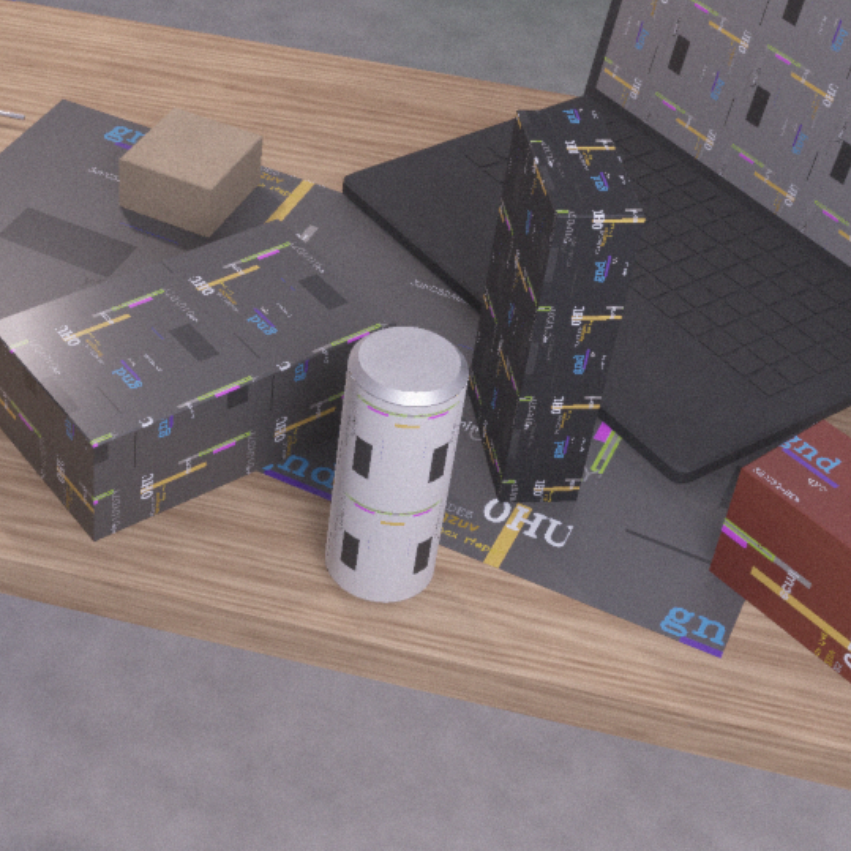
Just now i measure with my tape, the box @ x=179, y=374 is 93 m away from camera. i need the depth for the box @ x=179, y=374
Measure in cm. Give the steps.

93 m can't be right, so I'll go by the picture.
Actual size ≈ 12.2 cm
Edges: (148, 266), (240, 477)
Size in pixels = √((240 − 148)² + (477 − 266)²) = 230 px
Focal length ≈ 1790 px
Depth = focal length × actual size ÷ size in pixels = 1790 × 12.2 ÷ 230 = 94.9 cm
